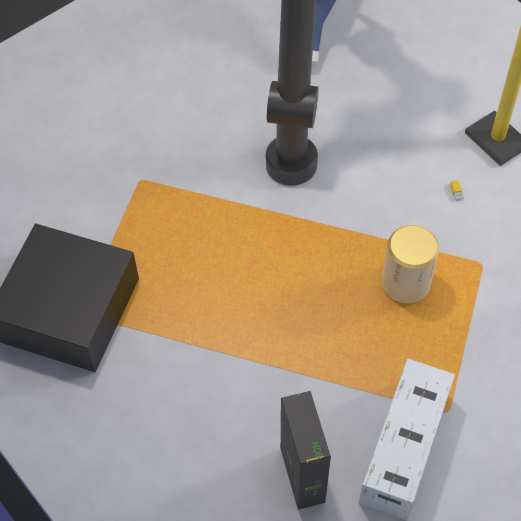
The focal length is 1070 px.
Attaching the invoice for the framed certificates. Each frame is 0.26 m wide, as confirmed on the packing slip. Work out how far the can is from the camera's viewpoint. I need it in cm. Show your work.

Actual size ≈ 7.1 cm
Opposite edges: (385, 259), (434, 269)
Size in pixels = √((434 - 385)² + (269 - 259)²) = 50 px
Depth = focal length × actual size / size in pixels = 1070 × 7.1 / 50 = 151.9 cm
